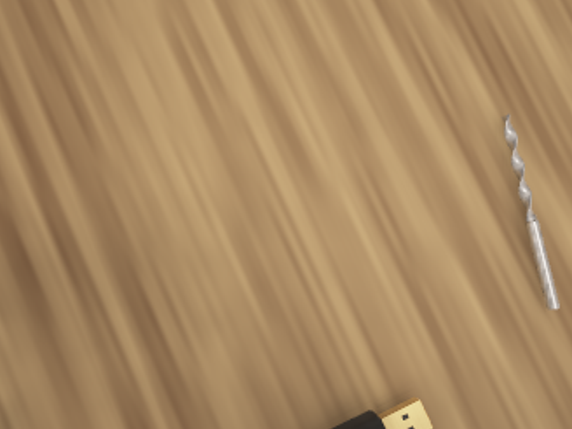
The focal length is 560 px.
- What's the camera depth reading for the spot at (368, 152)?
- 17 centimetres
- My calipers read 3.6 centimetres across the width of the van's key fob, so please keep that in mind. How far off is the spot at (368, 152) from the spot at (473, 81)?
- 4 centimetres
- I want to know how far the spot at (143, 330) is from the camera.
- 15 centimetres
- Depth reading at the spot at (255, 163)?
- 16 centimetres
